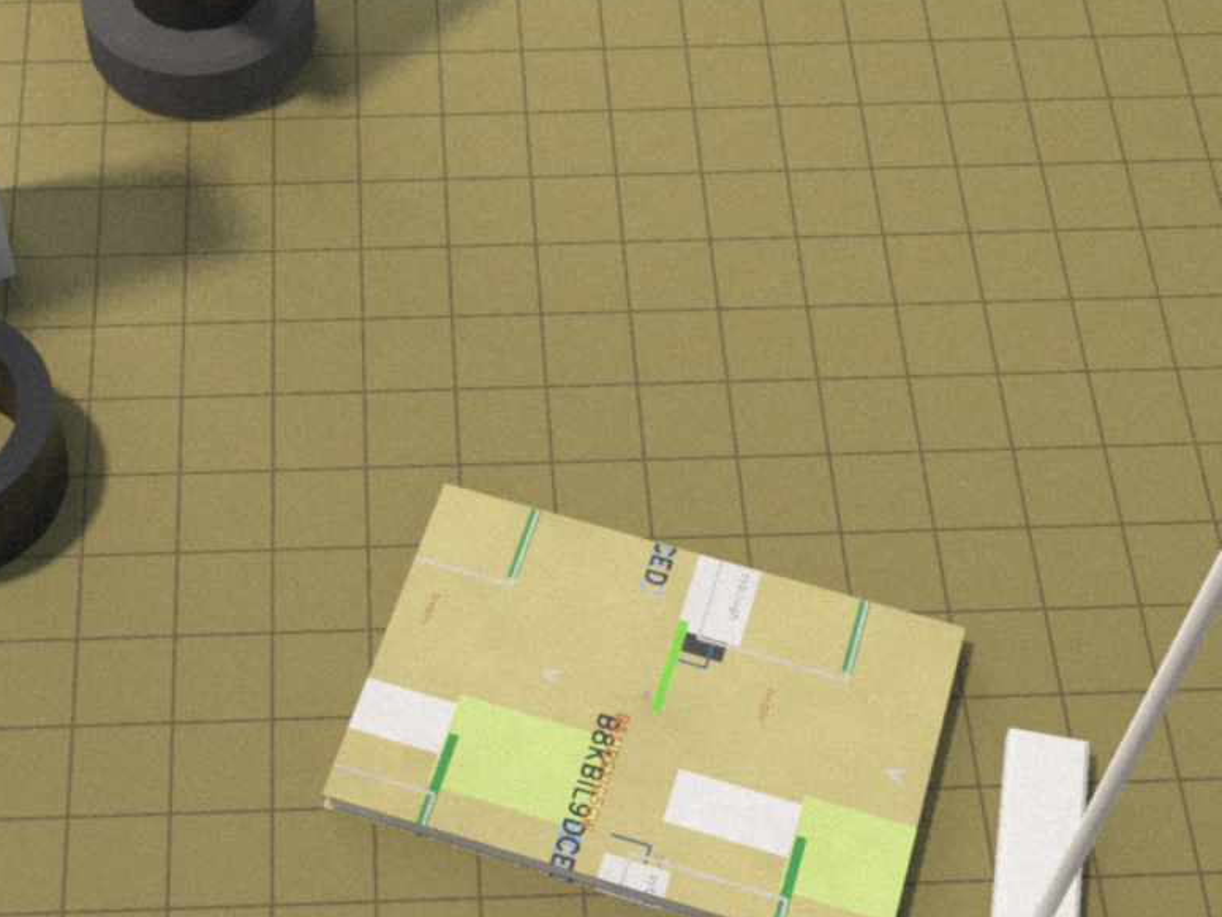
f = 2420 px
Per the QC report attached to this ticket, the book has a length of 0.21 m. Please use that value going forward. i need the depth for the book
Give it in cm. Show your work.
True size = 21.0 cm, as given
Endpoints: (383, 641), (922, 802)
Size in the image = √((922 − 383)² + (802 − 641)²) = 563 px
Distance from the camera = focal length × true size / size in the image = 2420 × 21.0 / 563 = 90.3 cm
